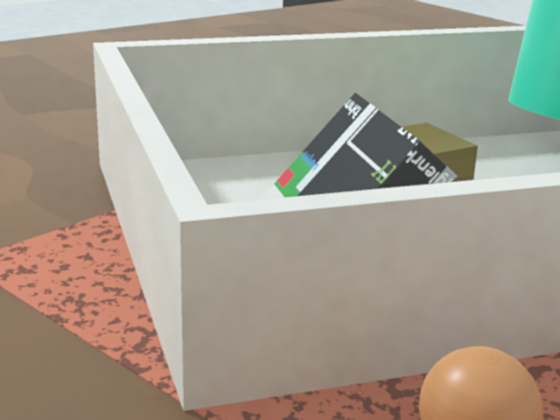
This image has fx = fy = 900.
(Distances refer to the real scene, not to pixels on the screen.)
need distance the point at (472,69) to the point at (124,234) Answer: 266 mm.
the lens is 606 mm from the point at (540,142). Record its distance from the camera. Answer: 606 mm.
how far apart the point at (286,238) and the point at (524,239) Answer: 95 mm.
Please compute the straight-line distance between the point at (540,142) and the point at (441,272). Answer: 301 mm.
